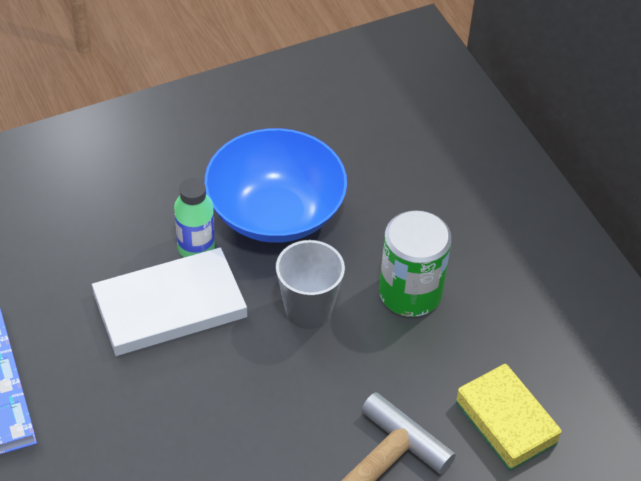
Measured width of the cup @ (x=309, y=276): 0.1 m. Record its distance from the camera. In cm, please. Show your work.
Real span ≈ 10.0 cm (from the question)
Edges: (277, 274), (337, 293)
Span in the image = √((337 − 277)² + (293 − 274)²) = 63 px
Focal length ≈ 1370 px
Distance = focal length × real span / span in the image = 1370 × 10.0 / 63 = 217.5 cm
